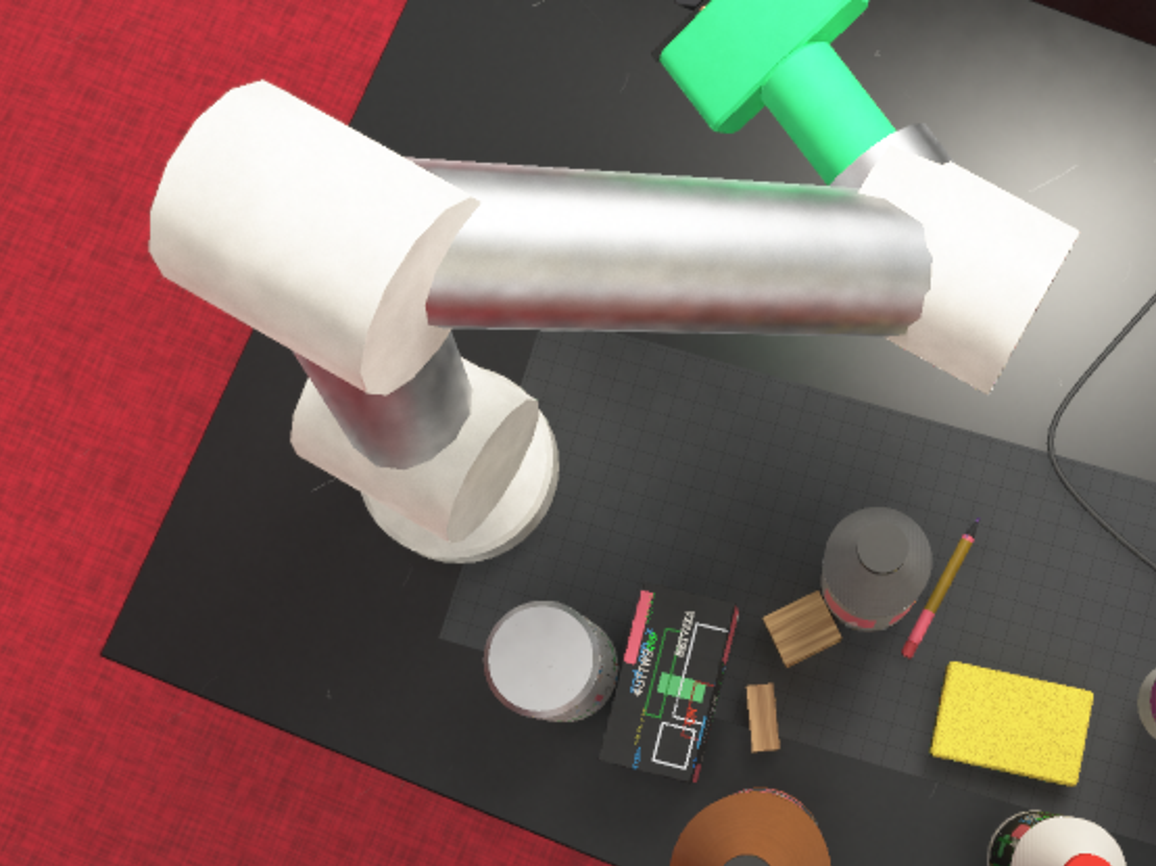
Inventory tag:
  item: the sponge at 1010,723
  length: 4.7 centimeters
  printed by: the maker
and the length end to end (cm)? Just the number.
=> 4.7
